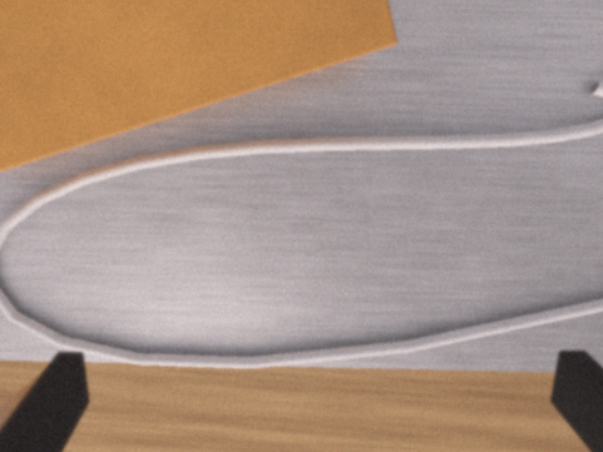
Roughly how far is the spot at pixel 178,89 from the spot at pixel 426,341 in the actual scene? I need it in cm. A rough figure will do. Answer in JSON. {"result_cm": 15}
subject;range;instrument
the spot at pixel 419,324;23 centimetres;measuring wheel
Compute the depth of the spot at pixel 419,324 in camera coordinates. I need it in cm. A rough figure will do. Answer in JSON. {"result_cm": 23}
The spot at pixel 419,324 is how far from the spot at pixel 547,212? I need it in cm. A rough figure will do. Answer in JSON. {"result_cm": 6}
